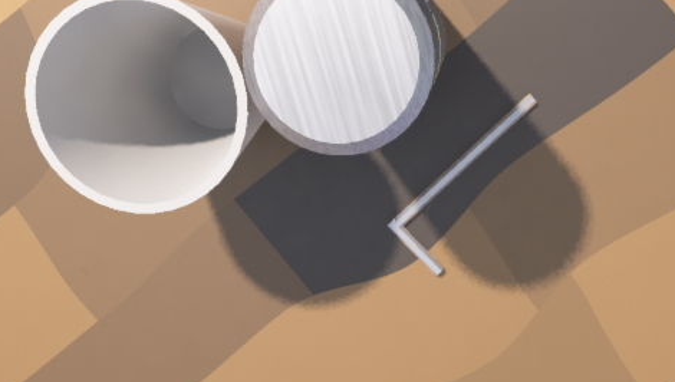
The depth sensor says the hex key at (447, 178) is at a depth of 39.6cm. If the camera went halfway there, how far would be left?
19.8cm
